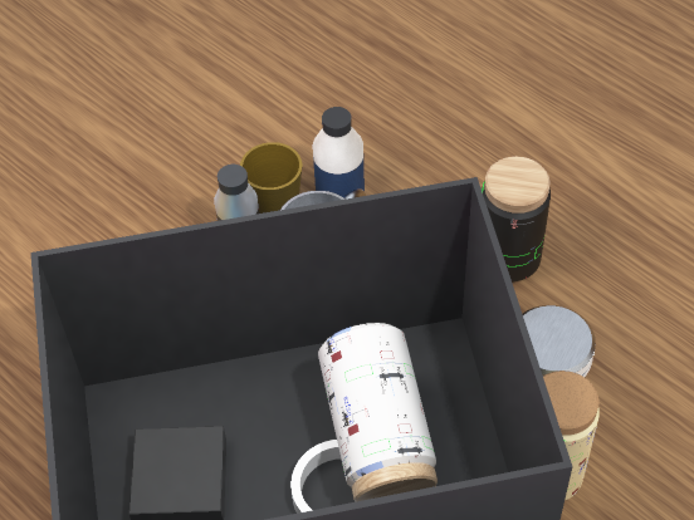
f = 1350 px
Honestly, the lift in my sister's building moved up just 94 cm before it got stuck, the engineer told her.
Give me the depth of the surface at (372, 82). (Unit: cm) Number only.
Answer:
159.6
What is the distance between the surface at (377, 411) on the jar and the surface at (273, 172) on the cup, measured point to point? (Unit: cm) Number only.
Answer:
36.6
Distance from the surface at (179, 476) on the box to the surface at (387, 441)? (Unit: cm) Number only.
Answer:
21
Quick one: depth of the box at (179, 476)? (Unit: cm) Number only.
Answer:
125.8
